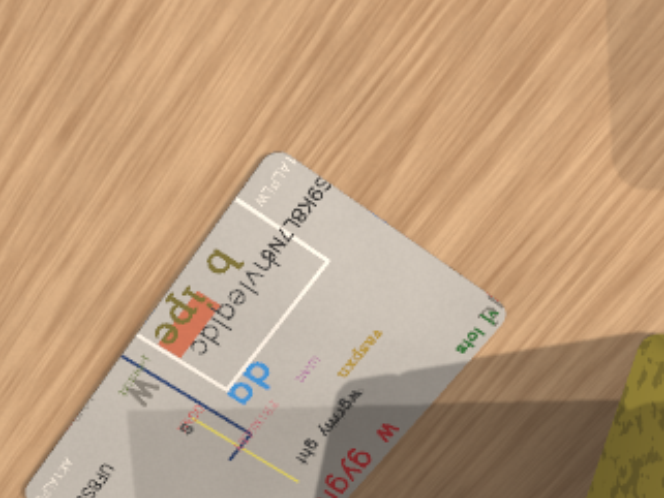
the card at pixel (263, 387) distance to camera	17.1 centimeters
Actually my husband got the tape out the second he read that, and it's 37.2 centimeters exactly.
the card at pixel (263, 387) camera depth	37.2 centimeters
